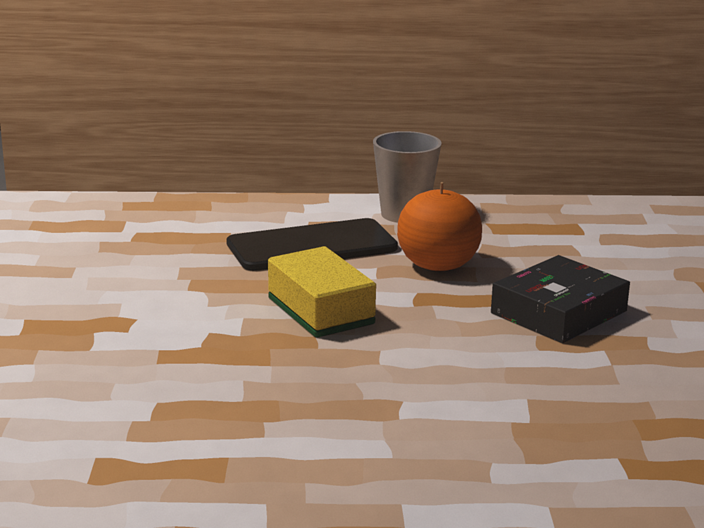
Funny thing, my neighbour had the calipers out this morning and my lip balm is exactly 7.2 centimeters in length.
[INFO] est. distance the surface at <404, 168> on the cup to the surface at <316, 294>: 25.2 centimeters
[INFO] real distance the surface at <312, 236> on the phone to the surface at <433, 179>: 13.8 centimeters
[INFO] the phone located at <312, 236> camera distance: 121.3 centimeters
